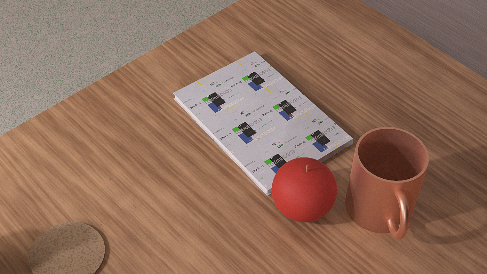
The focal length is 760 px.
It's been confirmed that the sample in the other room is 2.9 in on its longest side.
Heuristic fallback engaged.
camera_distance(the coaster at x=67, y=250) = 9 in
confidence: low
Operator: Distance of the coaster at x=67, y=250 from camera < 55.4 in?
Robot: yes
